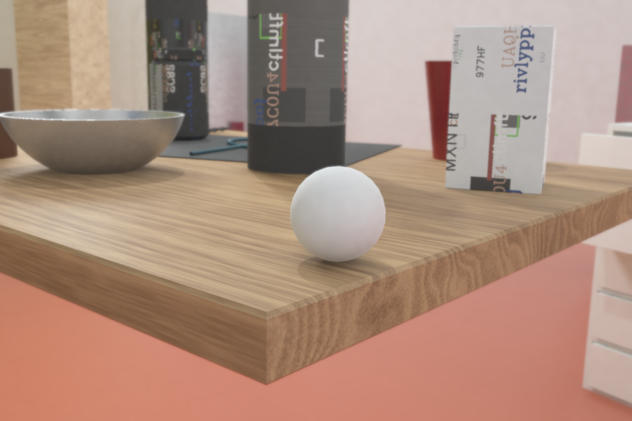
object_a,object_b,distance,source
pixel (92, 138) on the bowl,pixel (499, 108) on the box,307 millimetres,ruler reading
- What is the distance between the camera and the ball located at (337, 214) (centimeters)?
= 29.5
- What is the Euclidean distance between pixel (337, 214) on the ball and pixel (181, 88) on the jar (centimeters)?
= 57.4
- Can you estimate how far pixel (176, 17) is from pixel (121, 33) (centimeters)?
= 361.2
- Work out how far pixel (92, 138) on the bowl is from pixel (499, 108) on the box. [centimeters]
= 30.7
